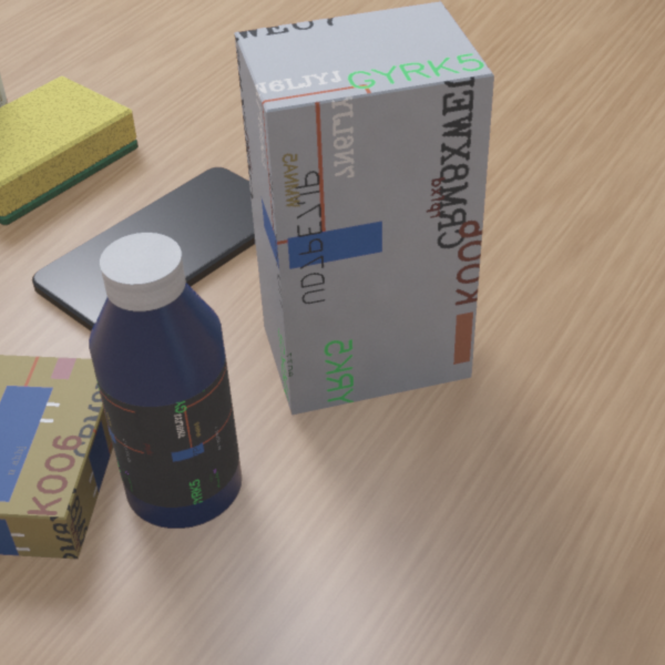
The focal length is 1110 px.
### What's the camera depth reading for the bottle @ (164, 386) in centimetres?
The depth is 41.9 centimeters.

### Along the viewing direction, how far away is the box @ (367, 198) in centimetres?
Maybe 45 centimeters.

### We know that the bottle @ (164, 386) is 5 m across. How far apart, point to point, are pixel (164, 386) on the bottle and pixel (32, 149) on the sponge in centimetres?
I'd say 28.4 centimeters.

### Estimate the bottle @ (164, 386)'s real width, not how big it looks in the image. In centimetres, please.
About 5 centimeters, going by the photo. Is 5 m a typo?

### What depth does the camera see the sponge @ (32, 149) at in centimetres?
Roughly 64.6 centimeters from the viewpoint.

